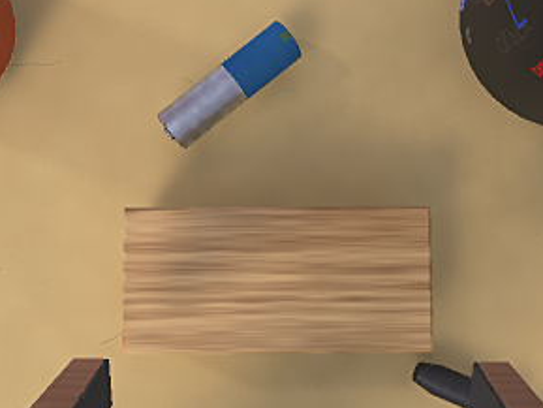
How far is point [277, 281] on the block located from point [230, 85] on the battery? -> 6.4 centimeters
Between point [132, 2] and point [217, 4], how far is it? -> 2.9 centimeters
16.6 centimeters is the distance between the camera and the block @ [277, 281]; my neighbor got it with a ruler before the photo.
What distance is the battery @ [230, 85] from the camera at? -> 18.4 centimeters
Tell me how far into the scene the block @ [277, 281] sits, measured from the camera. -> 16.6 centimeters
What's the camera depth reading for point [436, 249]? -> 19.1 centimeters
